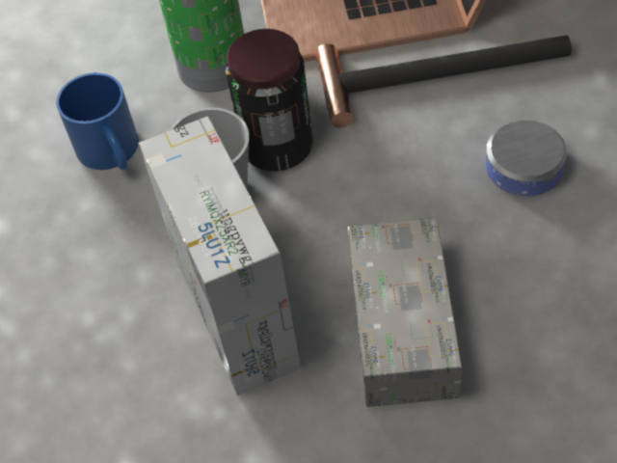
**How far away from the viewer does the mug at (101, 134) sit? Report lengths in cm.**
Roughly 117.2 centimetres.

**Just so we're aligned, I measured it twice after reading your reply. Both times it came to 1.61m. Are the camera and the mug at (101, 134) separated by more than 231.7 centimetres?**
No.

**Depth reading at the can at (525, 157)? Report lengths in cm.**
Roughly 156.5 centimetres.

